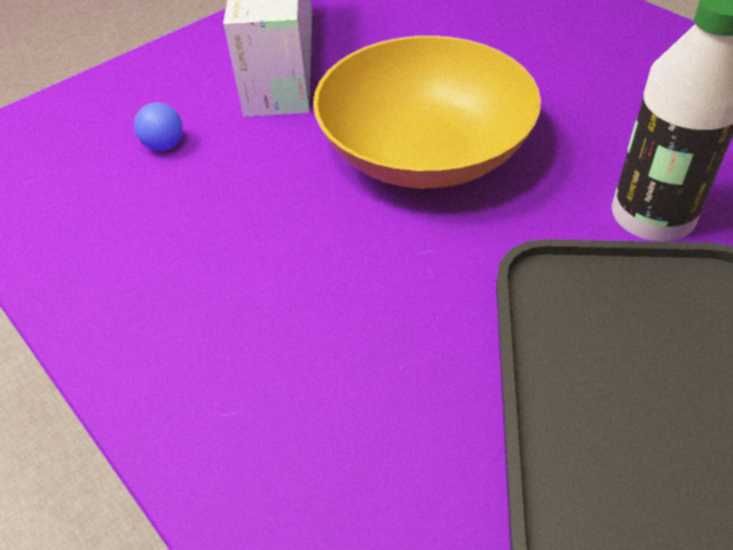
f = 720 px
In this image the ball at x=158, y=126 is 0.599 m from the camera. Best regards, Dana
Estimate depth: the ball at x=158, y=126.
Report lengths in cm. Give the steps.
Distance = 59.9 cm (your figure)
No estimate is needed, so the answer is 59.9 cm.
